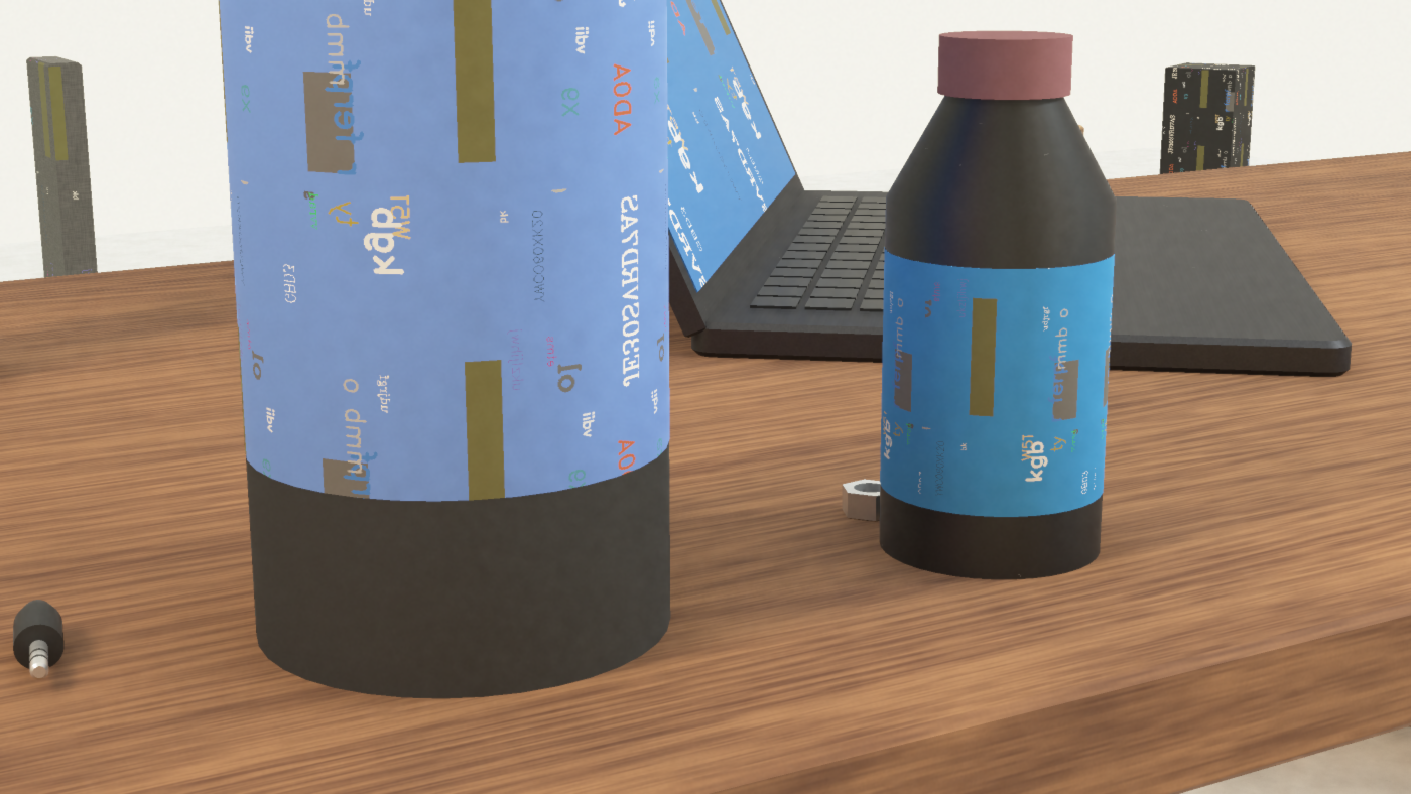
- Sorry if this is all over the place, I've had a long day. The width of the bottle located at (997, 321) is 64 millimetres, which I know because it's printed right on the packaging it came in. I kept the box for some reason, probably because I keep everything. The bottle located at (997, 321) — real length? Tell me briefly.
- 154 millimetres.
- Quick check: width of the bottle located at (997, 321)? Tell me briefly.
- 64 millimetres wide.
